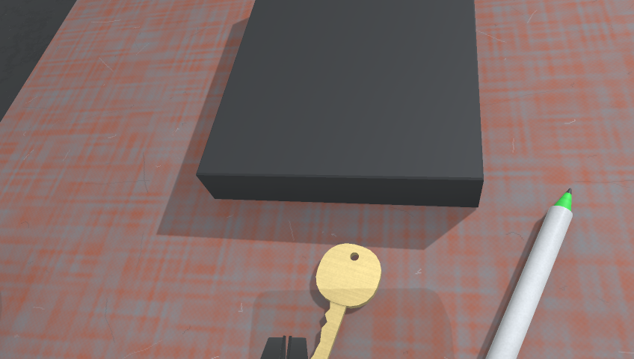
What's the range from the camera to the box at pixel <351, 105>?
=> 21.7 cm
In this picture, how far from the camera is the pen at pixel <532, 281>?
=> 17.1 cm
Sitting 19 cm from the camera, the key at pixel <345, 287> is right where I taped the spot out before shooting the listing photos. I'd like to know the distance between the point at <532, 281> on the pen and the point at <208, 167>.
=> 14.9 cm
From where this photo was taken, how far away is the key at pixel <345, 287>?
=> 19 cm
